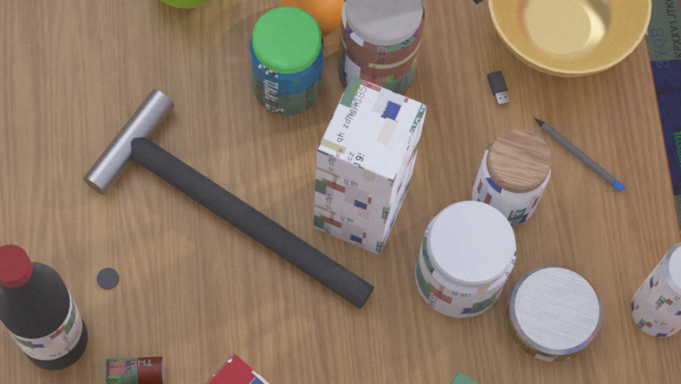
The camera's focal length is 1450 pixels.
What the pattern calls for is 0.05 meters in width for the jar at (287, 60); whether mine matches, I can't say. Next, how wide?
about 0.07 meters
